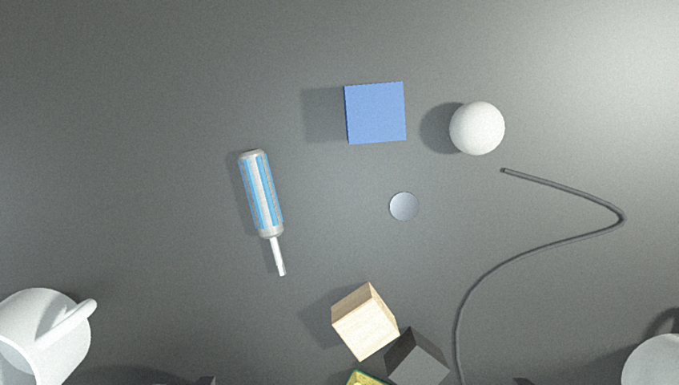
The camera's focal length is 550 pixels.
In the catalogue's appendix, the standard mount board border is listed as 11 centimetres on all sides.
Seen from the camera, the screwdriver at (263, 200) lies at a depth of 44.1 centimetres.
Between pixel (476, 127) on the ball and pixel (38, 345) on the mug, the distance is 36.4 centimetres.
